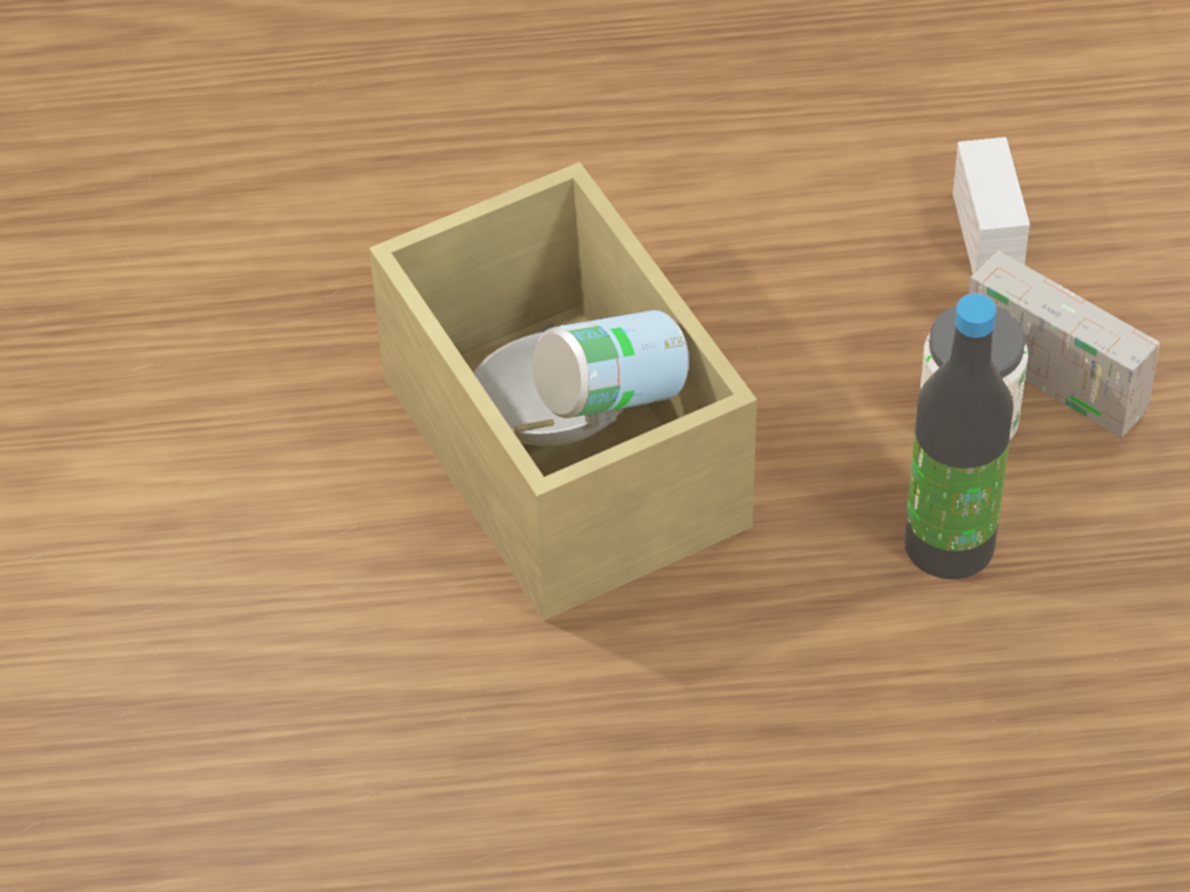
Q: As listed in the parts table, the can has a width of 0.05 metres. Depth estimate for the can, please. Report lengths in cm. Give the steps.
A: Actual size = 5.0 cm, as given
Edges: (603, 320), (618, 408)
Size in the image = sqrt((618 - 603)^2 + (408 - 320)^2) = 89 px
Focal length ≈ 3300 px
Distance = focal length * actual size / size in the image = 3300 * 5.0 / 89 = 185.4 cm
